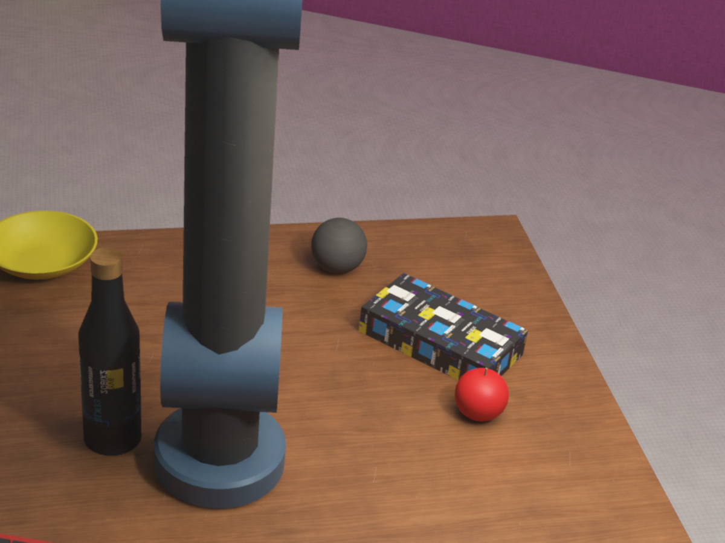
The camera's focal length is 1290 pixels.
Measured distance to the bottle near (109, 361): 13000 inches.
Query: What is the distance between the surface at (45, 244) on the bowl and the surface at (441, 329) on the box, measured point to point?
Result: 20.4 inches
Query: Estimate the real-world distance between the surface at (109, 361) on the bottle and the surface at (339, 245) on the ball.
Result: 16.2 inches
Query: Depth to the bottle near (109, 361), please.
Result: About 49.6 inches, going by the photo. Is 13000 inches a typo?
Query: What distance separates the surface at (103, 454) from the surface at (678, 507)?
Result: 53 inches
